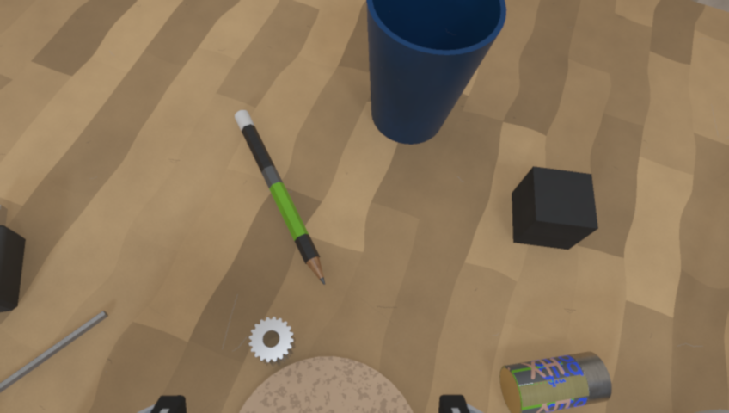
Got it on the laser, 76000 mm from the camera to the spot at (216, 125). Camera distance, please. It looks closer to 315 mm, so I'd double-check that 76000 mm.
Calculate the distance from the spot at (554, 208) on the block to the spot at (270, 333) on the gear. 174 mm.
